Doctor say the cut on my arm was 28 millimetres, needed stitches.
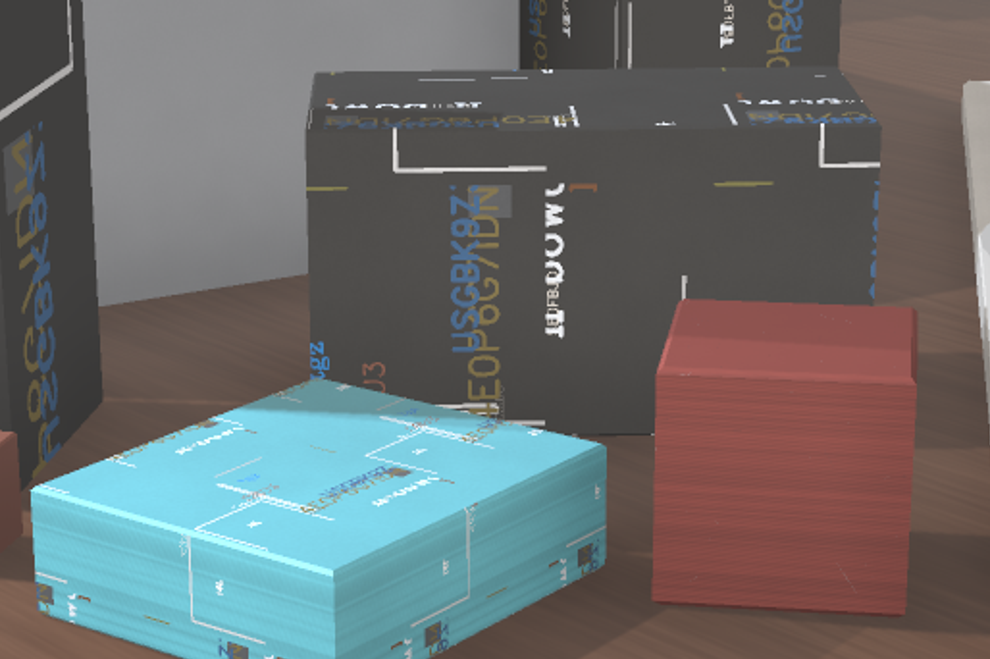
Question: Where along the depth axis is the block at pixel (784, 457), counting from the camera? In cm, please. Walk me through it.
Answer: True size ≈ 4.8 cm
Edge pixels: (655, 452), (911, 462)
Size in the image = √((911 - 655)² + (462 - 452)²) = 256 px
Focal length ≈ 2760 px
Depth = focal length × true size / size in the image = 2760 × 4.8 / 256 = 51.8 cm
